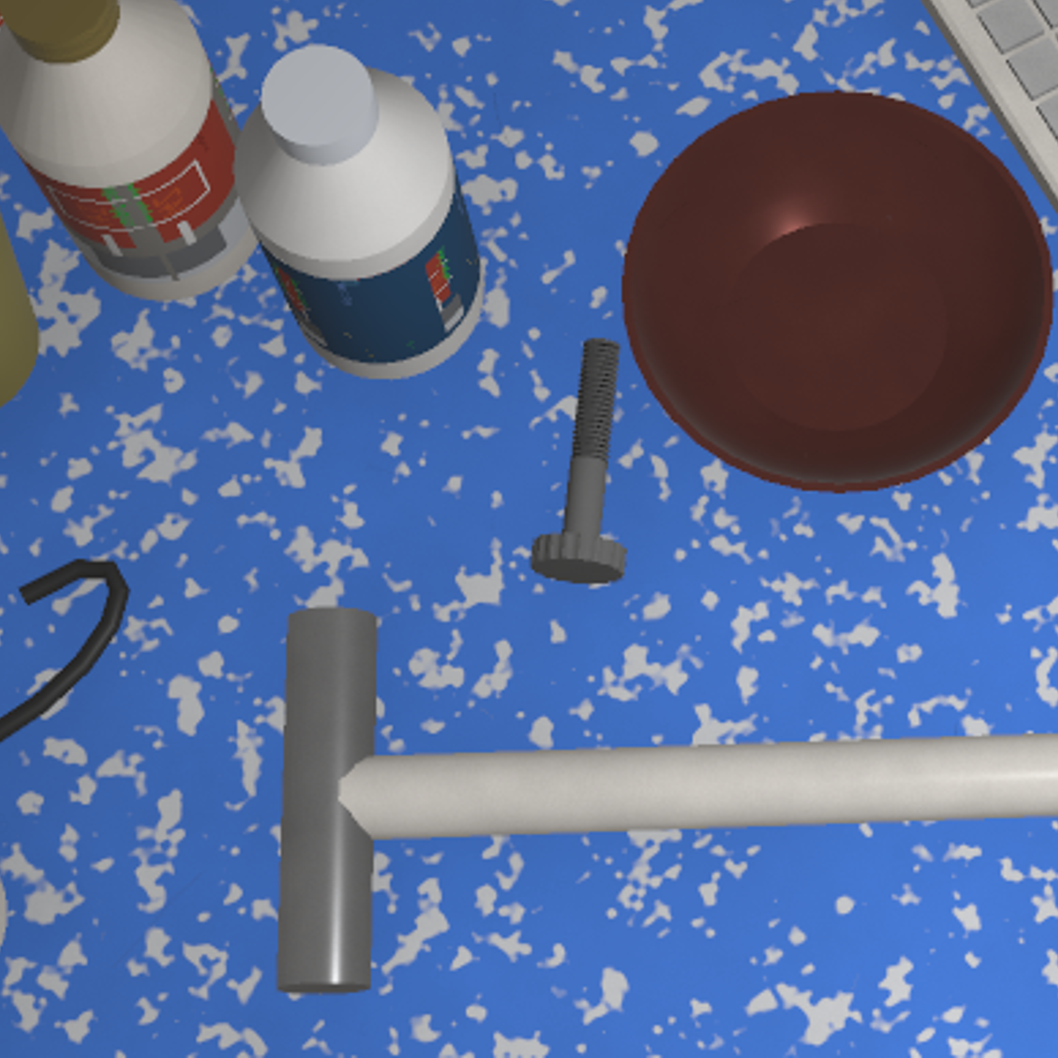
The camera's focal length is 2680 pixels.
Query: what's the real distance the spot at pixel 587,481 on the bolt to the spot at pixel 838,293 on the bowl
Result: around 0.104 m
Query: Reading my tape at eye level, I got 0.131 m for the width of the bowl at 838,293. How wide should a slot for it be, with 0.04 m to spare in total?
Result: 0.171 m
